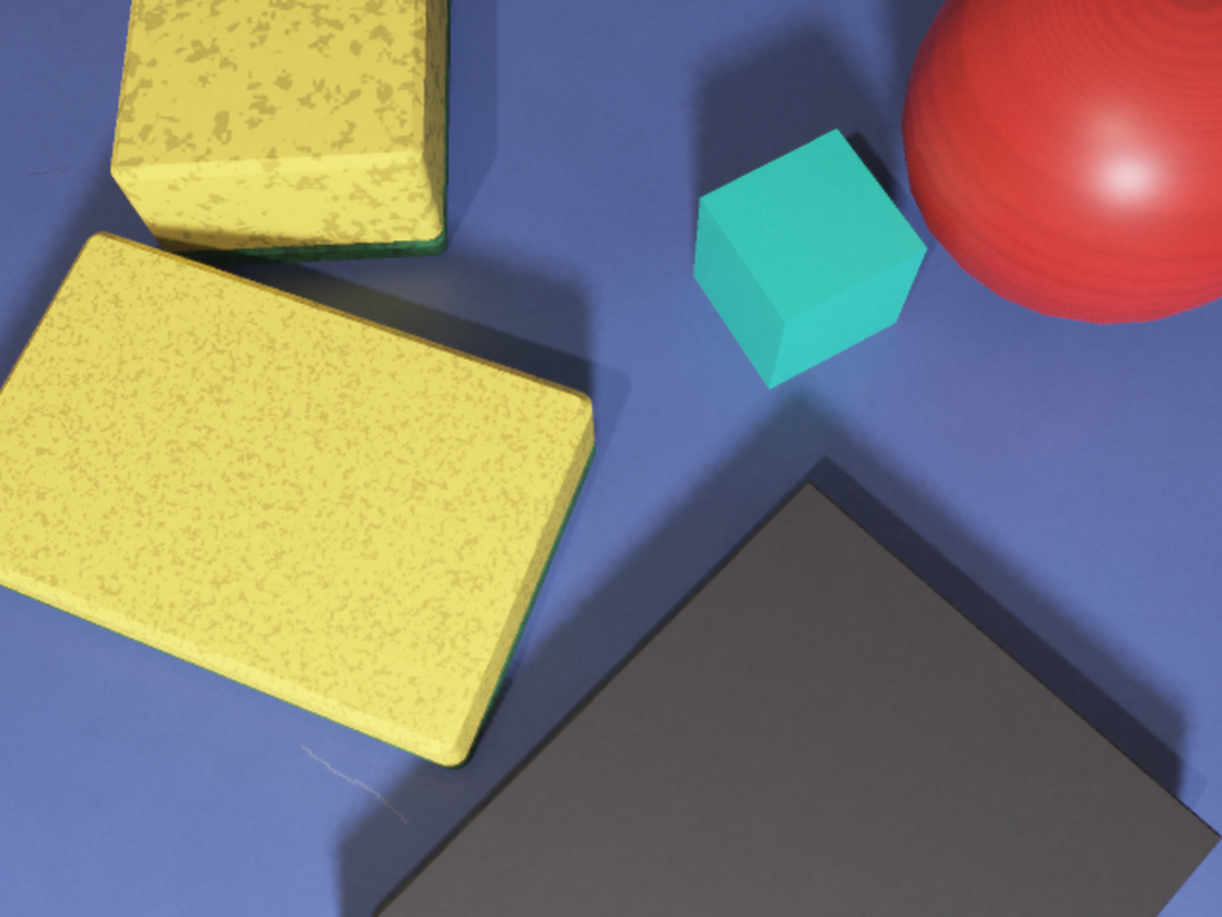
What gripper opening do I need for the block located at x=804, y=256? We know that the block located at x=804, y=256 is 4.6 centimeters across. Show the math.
True span ≈ 4.6 cm (as stated)
There's nothing to calculate: the width is 4.6 cm.
